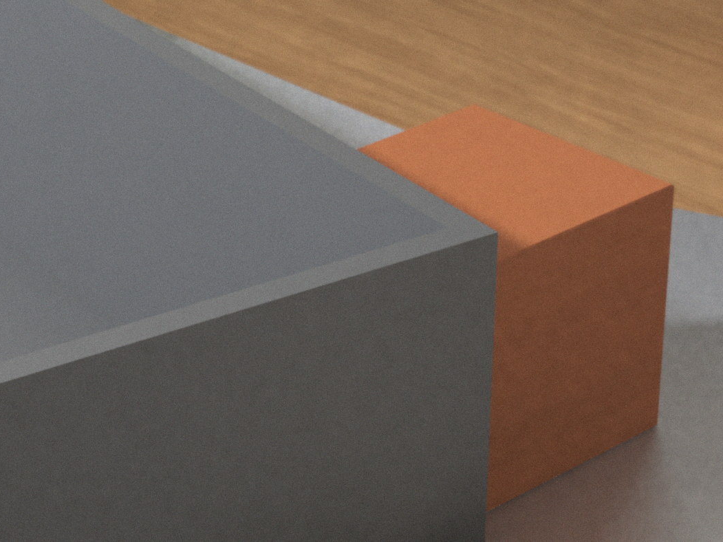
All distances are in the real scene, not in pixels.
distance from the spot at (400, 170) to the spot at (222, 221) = 1.6 in
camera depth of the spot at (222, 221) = 24.8 in
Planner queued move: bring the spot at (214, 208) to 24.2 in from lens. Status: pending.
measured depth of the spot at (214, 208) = 24.9 in
